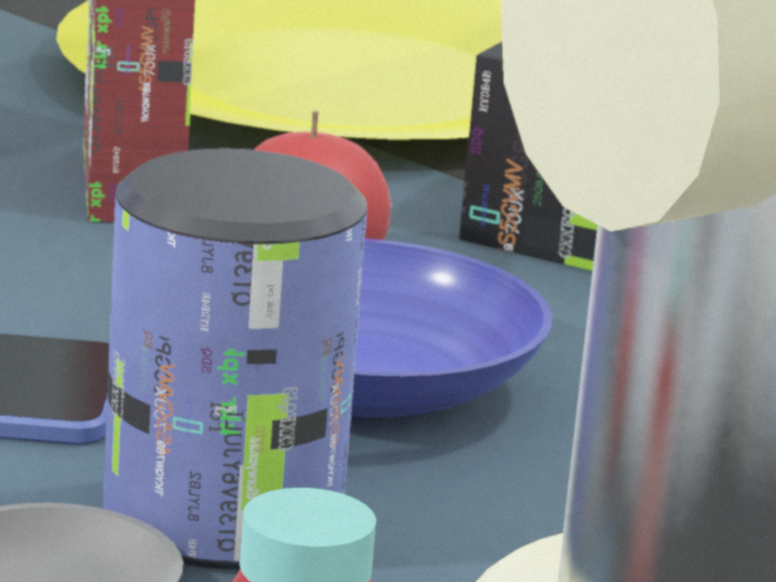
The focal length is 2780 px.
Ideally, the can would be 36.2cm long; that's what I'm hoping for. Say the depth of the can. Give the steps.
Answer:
Actual size ≈ 12.7 cm
Edges: (225, 568), (243, 149)
Apparent size = √((243 − 225)² + (568 − 149)²) = 419 px
Depth = focal length × actual size / apparent size = 2780 × 12.7 / 419 = 84.3 cm
